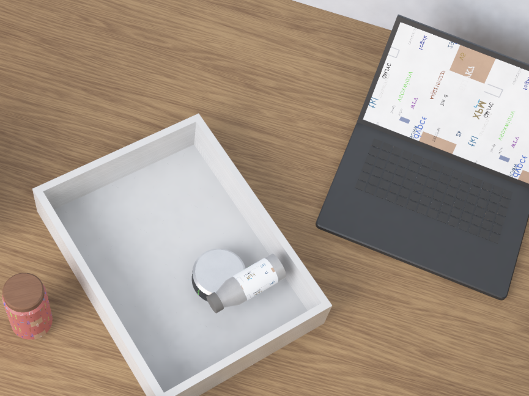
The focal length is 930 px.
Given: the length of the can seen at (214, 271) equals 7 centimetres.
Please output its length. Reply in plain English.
7 centimetres, as you mentioned.
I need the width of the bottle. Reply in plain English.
4 centimetres
